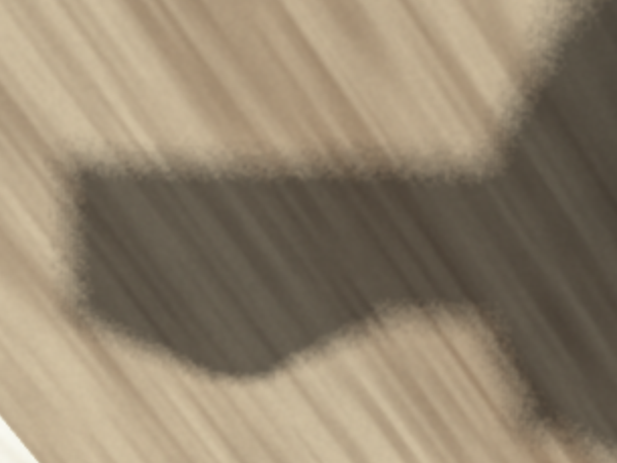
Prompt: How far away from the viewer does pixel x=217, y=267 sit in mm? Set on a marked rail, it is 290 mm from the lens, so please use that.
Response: 290

